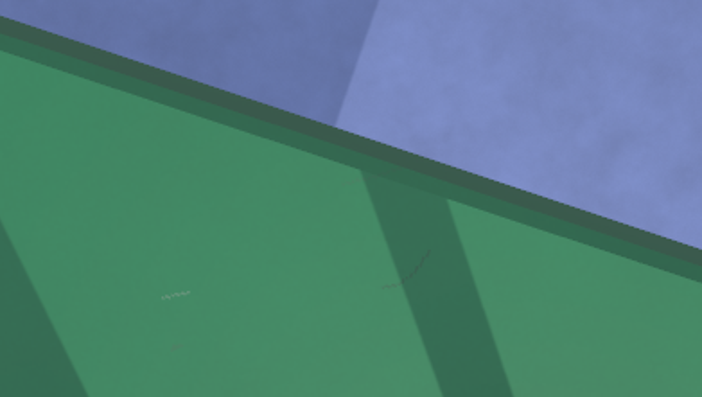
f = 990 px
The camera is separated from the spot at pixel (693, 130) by 1.077 meters.
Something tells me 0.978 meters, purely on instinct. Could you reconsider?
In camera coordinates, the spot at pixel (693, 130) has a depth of 1.077 meters.
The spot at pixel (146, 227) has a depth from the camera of 0.134 meters.
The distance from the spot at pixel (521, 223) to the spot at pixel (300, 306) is 0.032 meters.
